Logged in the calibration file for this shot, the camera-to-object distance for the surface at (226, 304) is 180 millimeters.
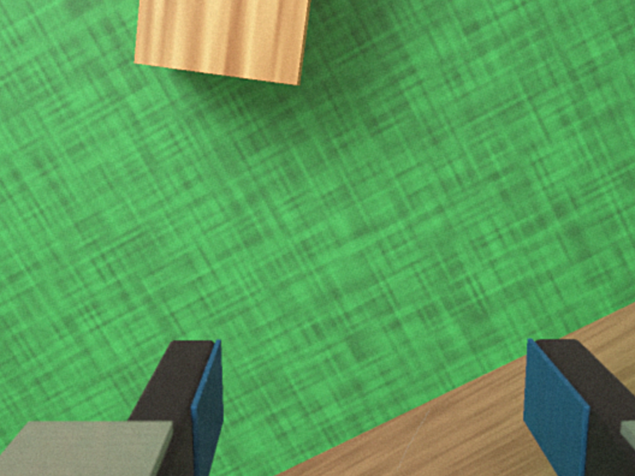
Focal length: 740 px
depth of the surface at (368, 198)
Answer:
The surface at (368, 198) is at a depth of 175 millimeters.
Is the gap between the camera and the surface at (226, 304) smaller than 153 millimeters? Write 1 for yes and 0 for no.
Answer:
0
